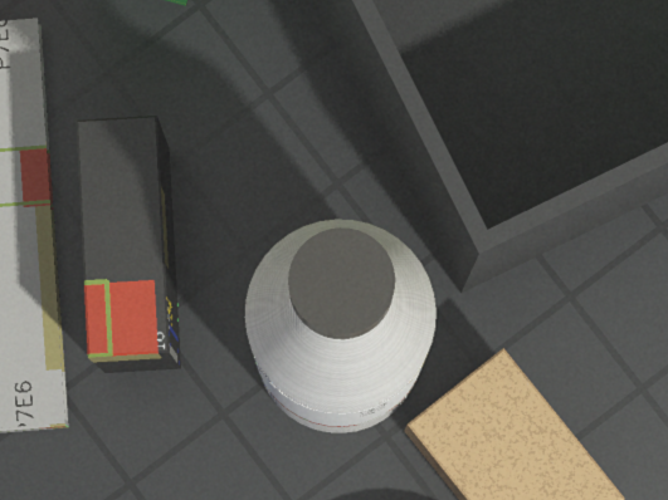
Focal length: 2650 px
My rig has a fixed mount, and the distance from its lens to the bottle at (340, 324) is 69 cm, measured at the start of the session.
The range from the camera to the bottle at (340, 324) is 69 cm.
